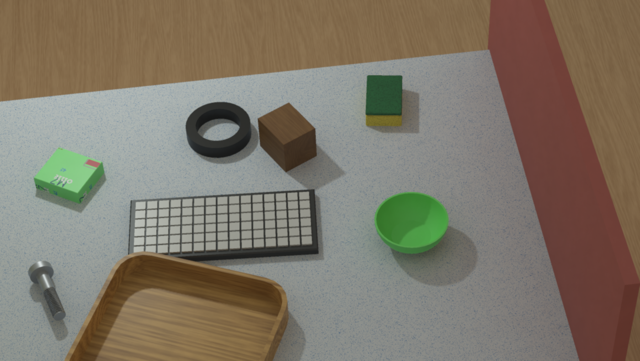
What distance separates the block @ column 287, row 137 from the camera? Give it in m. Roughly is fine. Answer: Approximately 2.5 m
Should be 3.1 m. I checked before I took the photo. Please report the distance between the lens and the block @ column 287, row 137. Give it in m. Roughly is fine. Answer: 3.1 m
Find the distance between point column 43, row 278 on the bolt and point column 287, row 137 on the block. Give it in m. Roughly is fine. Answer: Approximately 0.6 m
